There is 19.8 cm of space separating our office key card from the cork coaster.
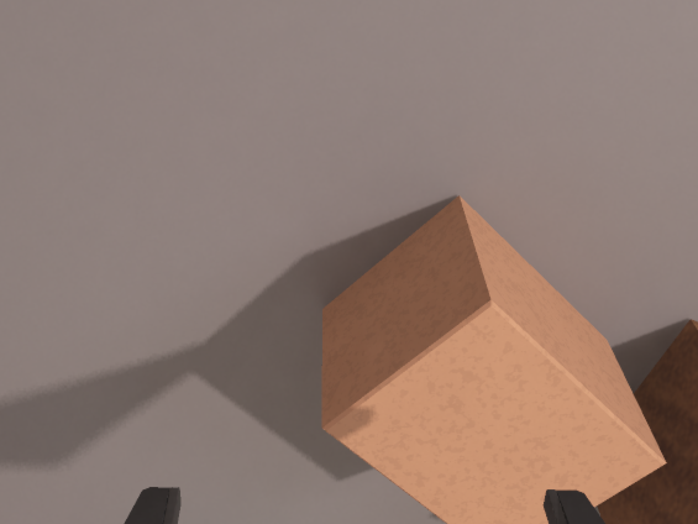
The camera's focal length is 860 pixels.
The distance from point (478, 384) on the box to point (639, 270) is 7.4 cm.
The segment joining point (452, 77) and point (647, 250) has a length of 7.5 cm.
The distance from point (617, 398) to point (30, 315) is 16.2 cm.
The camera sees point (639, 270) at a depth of 24.2 cm.
